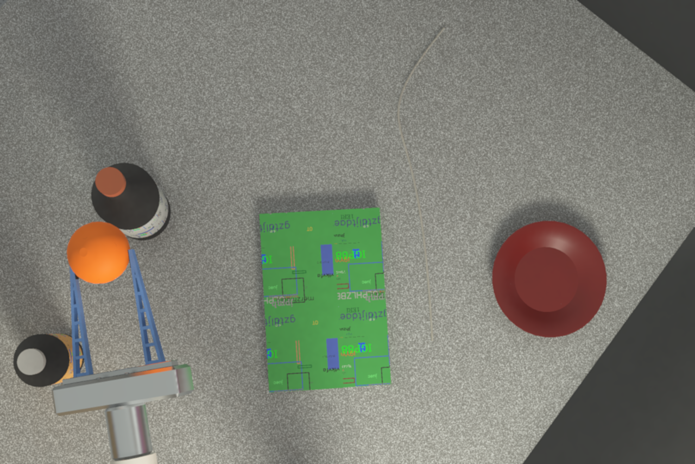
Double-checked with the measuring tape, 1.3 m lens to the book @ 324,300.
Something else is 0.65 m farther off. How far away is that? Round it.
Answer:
1.95 m
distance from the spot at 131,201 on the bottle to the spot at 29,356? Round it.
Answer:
0.2 m
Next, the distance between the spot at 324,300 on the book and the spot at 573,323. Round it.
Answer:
0.31 m
